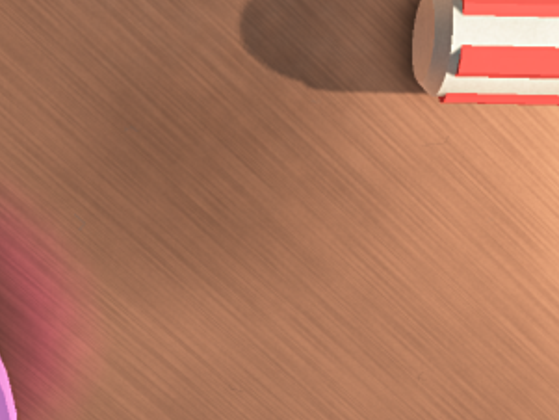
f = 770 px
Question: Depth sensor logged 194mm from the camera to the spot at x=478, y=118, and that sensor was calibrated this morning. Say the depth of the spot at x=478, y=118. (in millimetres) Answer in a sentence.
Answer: Measured from the camera, the spot at x=478, y=118 is 194mm away.

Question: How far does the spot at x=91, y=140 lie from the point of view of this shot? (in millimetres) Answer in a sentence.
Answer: The spot at x=91, y=140 sits 189mm from the camera.

